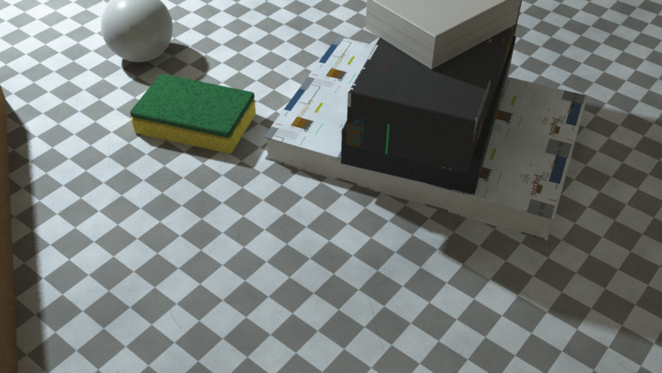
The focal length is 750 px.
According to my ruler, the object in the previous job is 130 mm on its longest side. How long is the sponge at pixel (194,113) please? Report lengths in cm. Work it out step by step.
Depth ≈ 64.2 cm
Opposite edges: (138, 100), (248, 124)
Size in the image = √((248 - 138)² + (124 - 100)²) = 113 px
Real size = depth × size in the image / focal length = 64.2 × 113 / 750 = 9.7 cm
